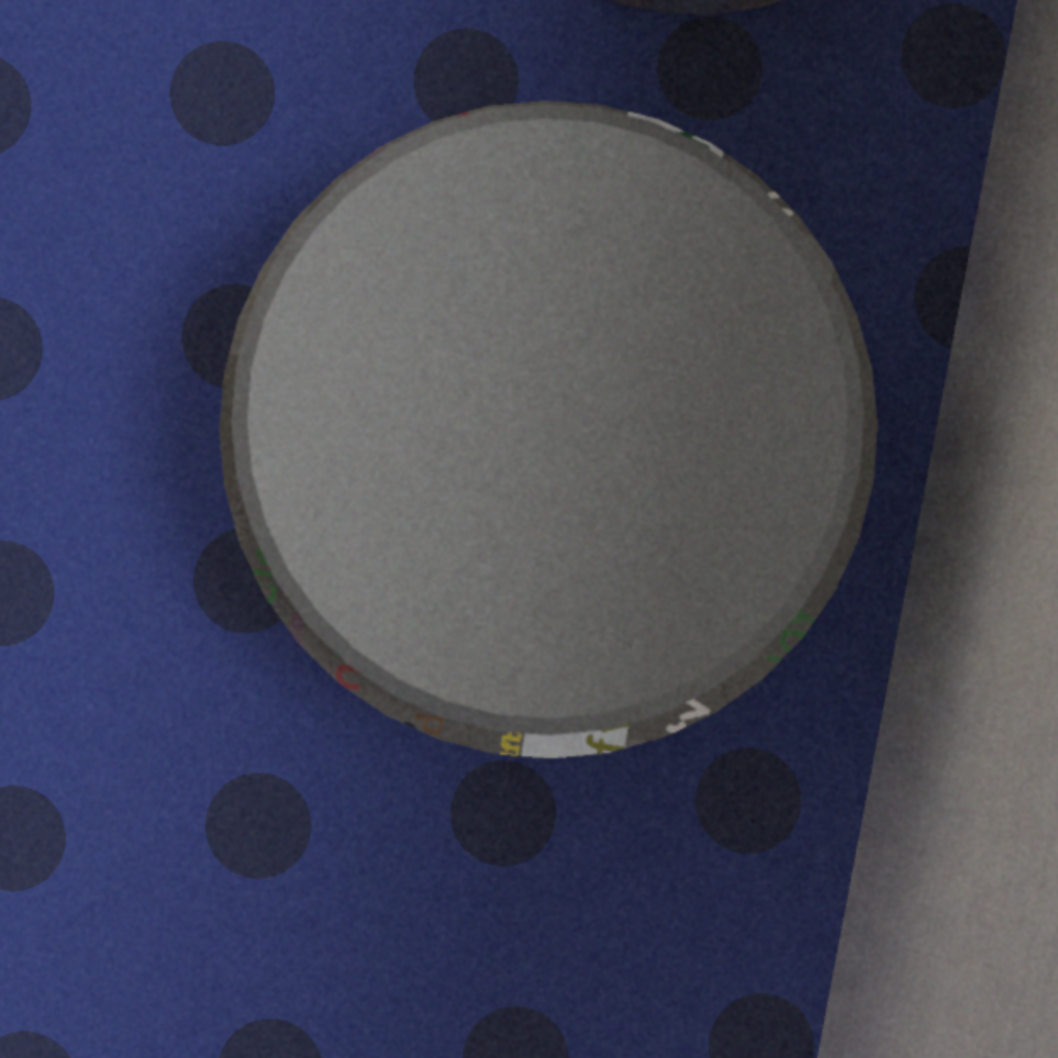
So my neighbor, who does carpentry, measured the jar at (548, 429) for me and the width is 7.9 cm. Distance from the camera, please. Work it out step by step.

True size ≈ 7.9 cm (from the question)
Opposite edges: (317, 198), (779, 661)
Size in pixels = √((779 − 317)² + (661 − 198)²) = 654 px
Focal length ≈ 3520 px
Distance from the camera = focal length × true size / size in pixels = 3520 × 7.9 / 654 = 42.5 cm
